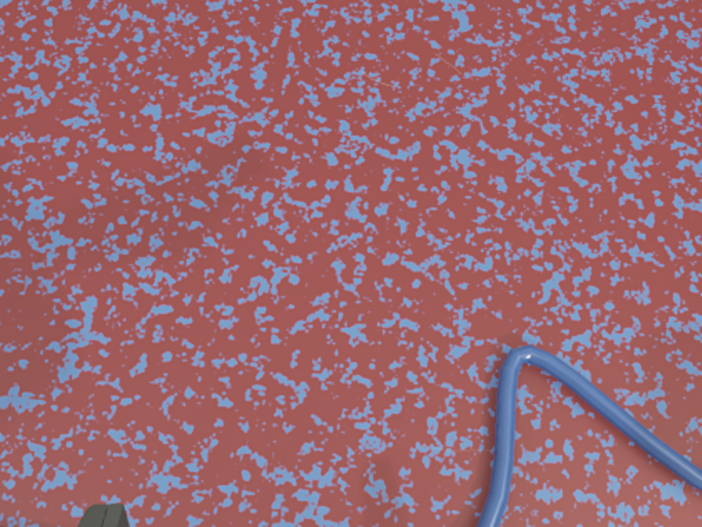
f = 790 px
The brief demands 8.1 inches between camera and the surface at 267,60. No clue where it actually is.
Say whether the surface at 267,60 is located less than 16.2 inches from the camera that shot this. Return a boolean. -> true
